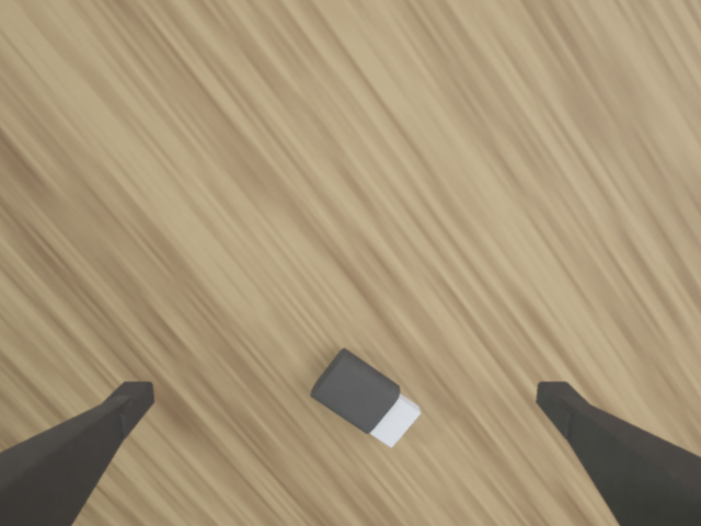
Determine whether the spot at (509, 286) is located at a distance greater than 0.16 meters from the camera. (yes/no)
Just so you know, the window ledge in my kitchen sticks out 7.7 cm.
yes

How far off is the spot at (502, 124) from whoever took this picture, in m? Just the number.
0.187

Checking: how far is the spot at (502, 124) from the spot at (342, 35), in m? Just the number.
0.072

